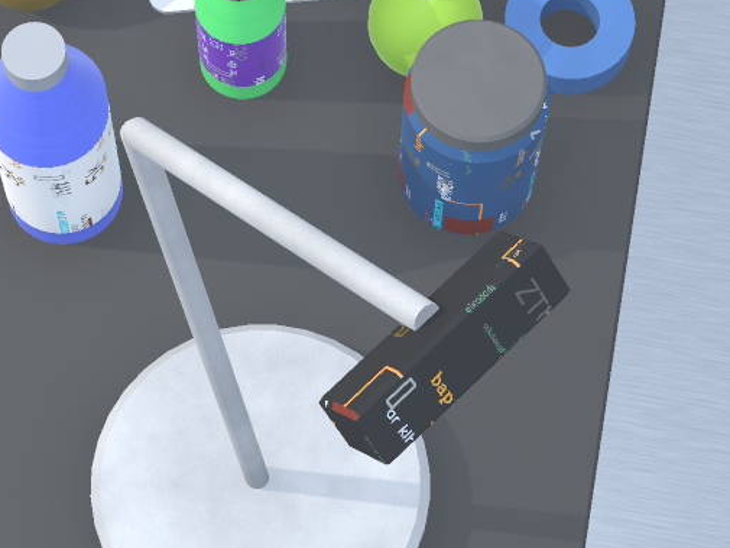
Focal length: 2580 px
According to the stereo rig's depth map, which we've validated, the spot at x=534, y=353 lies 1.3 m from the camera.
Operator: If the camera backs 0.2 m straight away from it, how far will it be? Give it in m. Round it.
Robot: 1.5 m.
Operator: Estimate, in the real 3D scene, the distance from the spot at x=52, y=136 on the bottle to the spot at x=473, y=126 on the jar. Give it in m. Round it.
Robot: 0.2 m.
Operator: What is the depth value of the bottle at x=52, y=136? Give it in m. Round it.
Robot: 1.2 m.
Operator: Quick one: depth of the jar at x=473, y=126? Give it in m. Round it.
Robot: 1.2 m.
